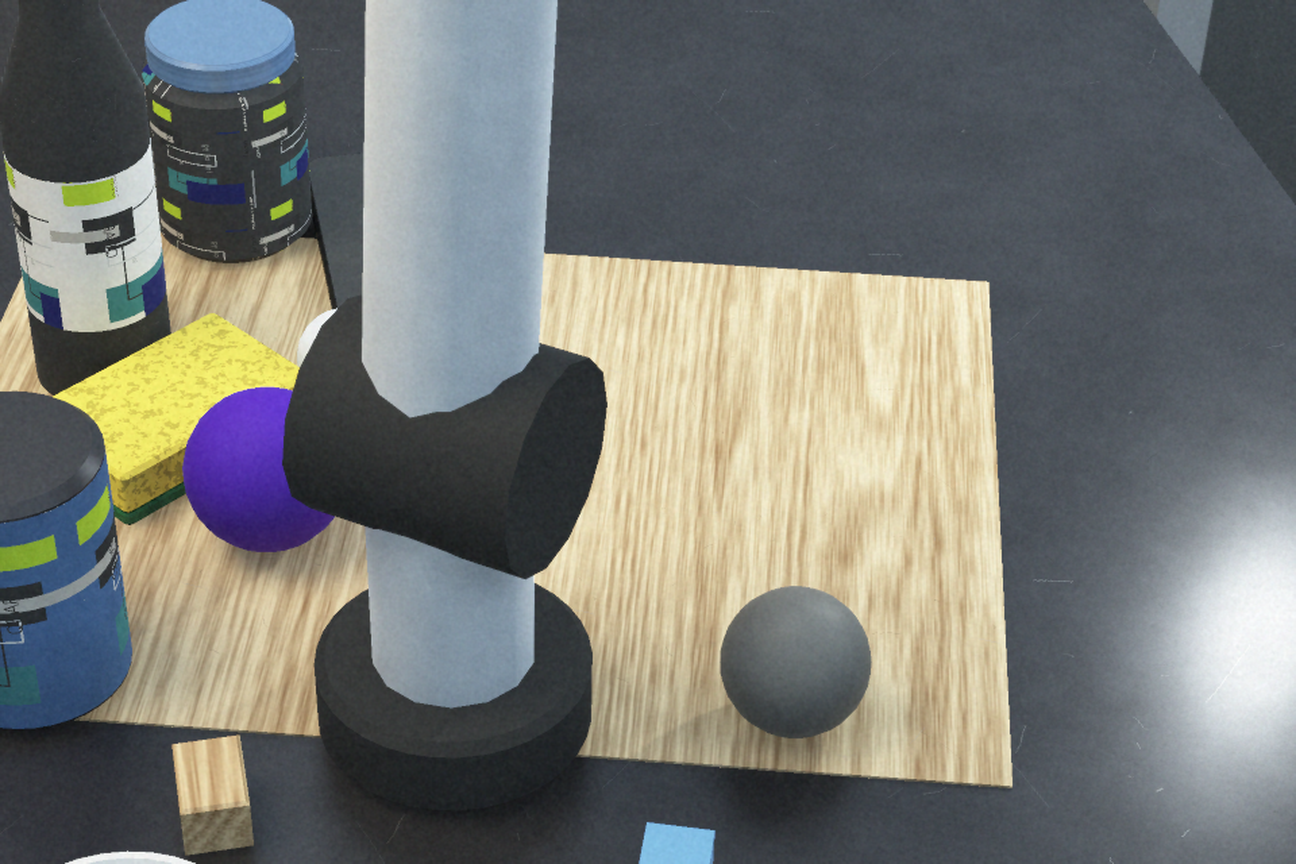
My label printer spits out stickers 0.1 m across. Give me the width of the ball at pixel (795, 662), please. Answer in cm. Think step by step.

Depth ≈ 95.9 cm
Edges: (742, 608), (848, 714)
Size in pixels = √((848 − 742)² + (714 − 608)²) = 150 px
Focal length ≈ 2600 px
True size = depth × size in pixels / focal length = 95.9 × 150 / 2600 = 5.5 cm
